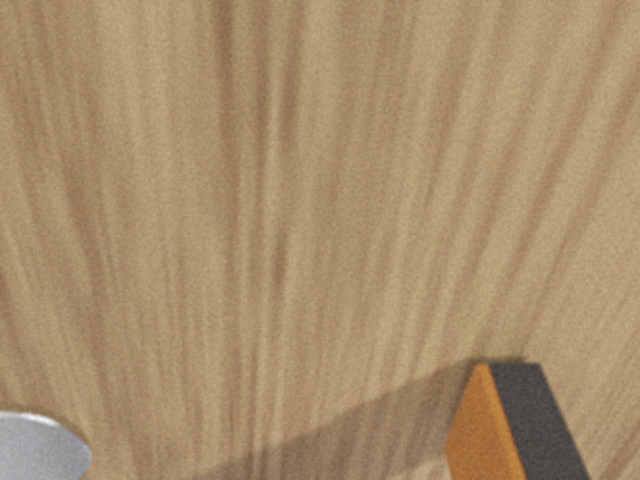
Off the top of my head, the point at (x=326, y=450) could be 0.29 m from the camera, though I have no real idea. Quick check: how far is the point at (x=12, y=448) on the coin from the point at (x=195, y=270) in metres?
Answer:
0.049 m.
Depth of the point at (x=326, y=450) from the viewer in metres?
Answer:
0.133 m.
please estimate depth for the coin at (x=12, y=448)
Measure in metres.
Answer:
0.118 m.
